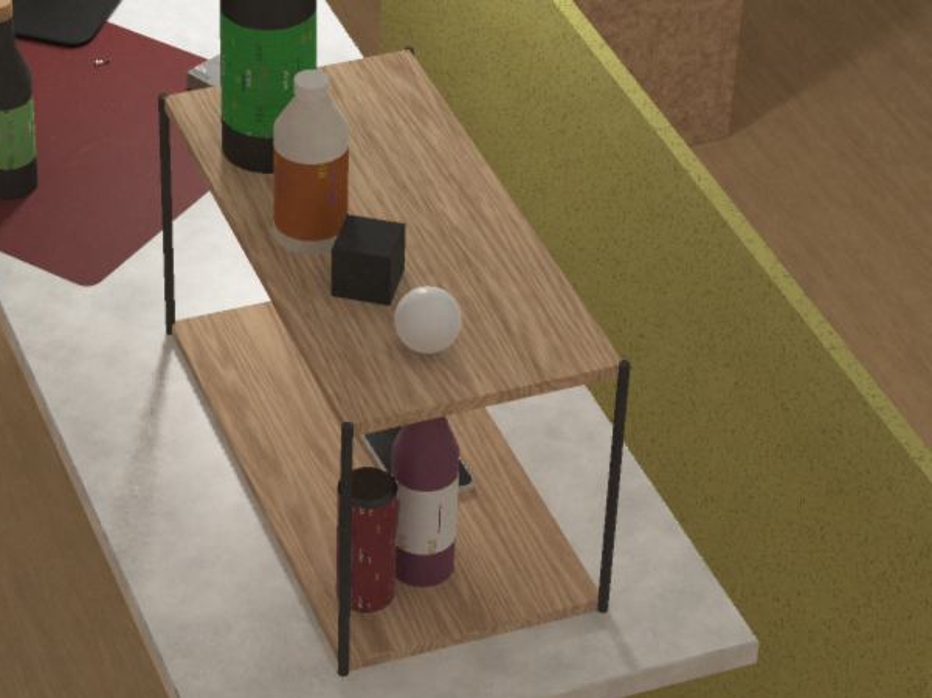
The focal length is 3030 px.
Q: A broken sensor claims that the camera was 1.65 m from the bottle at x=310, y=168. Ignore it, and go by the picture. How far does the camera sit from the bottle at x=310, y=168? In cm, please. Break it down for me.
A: Physical size ~ 6.5 cm
Edge pixels: (273, 162), (348, 162)
Size in the image = 348 - 273 = 75 px
Distance from the camera = focal length * physical size / size in the image = 3030 * 6.5 / 75 = 262.6 cm
